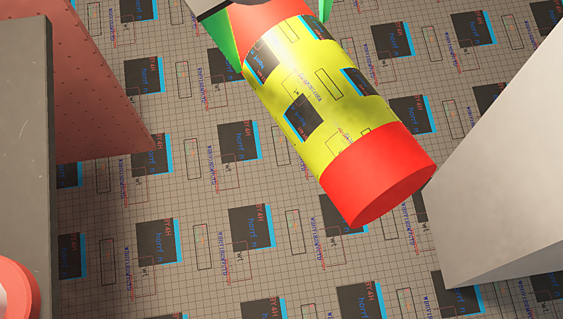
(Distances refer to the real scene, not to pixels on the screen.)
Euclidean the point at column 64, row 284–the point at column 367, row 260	78.9 cm
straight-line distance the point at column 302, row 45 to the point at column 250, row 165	115 cm
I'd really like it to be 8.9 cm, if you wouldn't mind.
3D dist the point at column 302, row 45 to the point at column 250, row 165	115 cm
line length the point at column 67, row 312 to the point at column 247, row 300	46 cm
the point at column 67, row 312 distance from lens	142.6 cm
